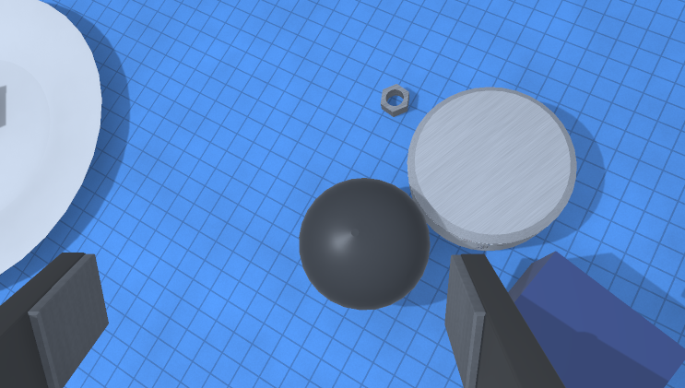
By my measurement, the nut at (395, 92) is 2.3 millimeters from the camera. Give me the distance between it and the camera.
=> About 304 millimeters, going by the photo. Is 2.3 millimeters a typo?
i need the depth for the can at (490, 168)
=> 252 millimeters
